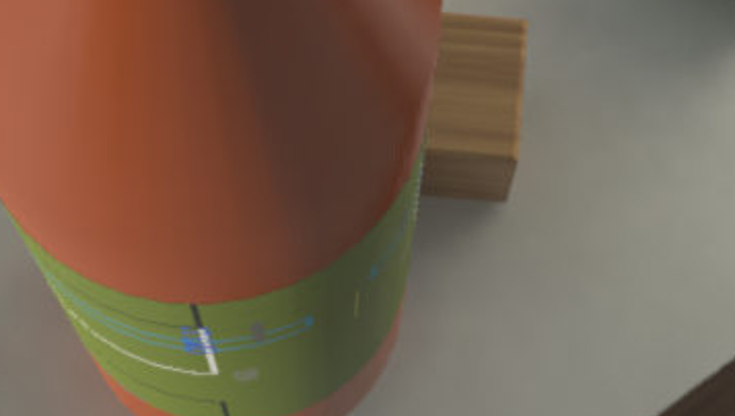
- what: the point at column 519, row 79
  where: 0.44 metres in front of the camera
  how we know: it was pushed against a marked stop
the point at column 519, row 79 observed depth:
0.44 metres
